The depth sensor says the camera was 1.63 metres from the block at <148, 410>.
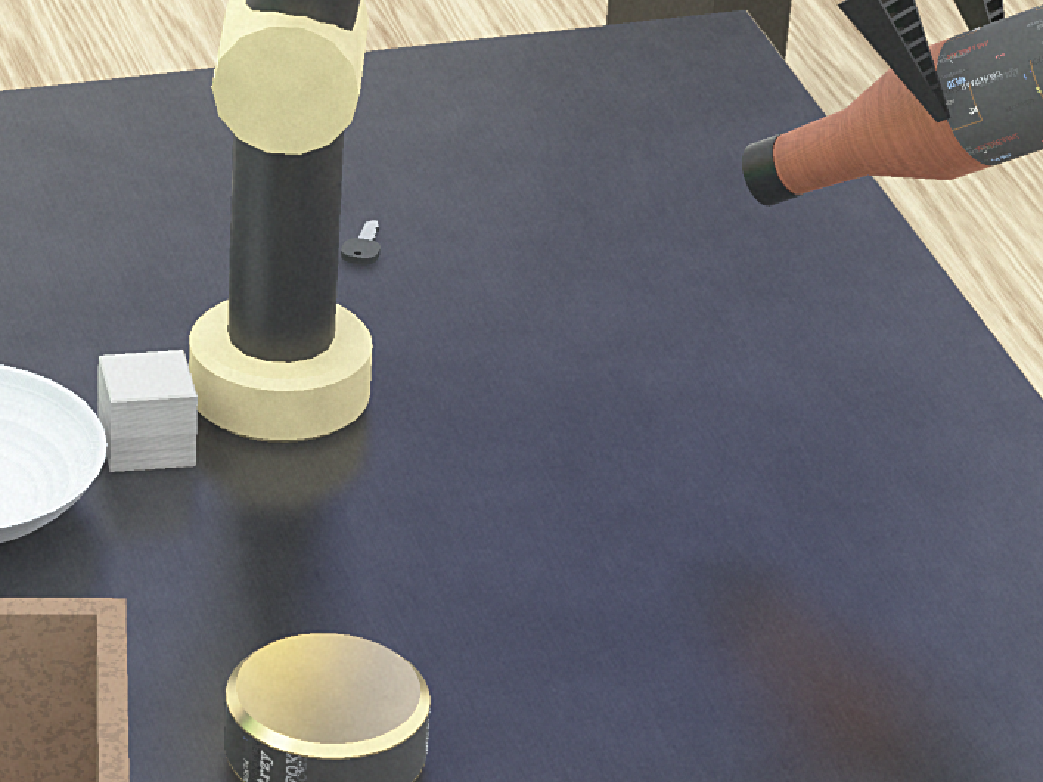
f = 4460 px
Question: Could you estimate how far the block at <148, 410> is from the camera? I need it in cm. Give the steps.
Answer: Distance ≈ 163.0 cm (your figure)
So the depth is 163.0 cm.
